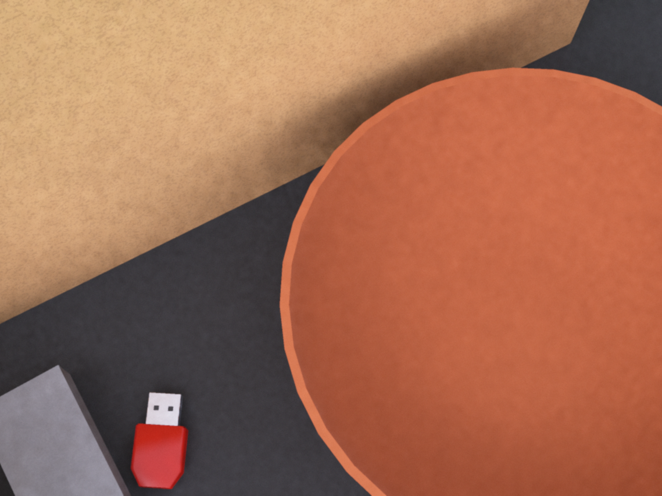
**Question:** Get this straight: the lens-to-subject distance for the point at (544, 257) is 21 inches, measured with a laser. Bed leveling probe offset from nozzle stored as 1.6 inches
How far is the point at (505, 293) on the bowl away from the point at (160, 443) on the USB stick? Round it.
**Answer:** 8 inches

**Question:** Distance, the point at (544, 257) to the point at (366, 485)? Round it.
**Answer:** 7 inches

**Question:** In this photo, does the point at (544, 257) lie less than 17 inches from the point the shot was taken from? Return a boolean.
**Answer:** False

